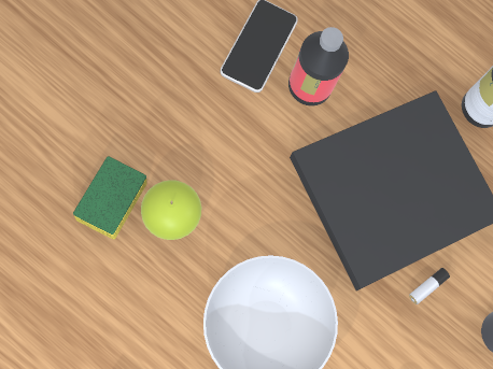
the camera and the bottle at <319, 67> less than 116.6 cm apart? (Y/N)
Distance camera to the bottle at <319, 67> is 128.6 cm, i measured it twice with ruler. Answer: N
